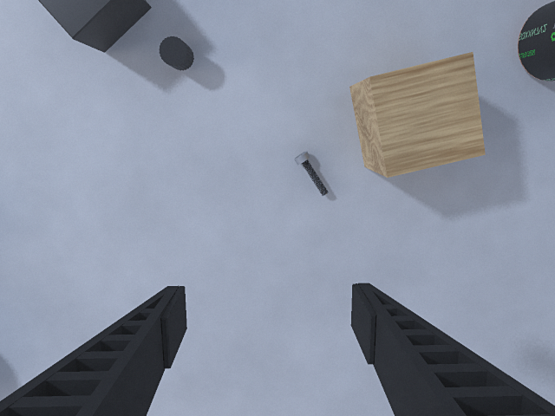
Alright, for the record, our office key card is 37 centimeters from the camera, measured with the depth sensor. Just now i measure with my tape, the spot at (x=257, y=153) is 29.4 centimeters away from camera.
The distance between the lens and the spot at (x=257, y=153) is 29.4 centimeters.
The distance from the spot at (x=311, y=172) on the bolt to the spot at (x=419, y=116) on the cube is 8.8 centimeters.
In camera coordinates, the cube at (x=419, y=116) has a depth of 23 centimeters.
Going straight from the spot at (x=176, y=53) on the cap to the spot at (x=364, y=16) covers 13.4 centimeters.
